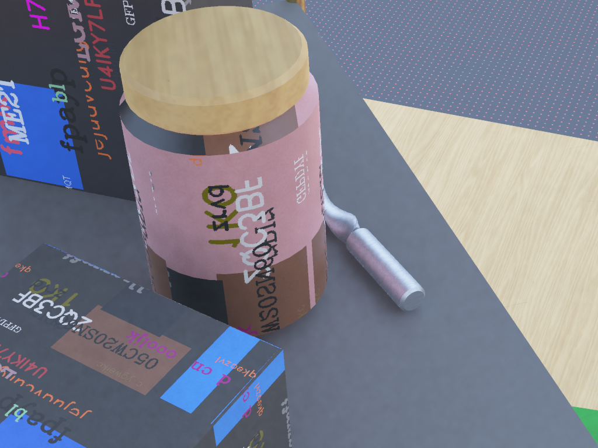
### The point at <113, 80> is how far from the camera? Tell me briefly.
The camera sees the point at <113, 80> at a depth of 46.7 cm.

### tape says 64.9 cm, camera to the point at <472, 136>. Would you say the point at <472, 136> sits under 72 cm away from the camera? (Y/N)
Y.

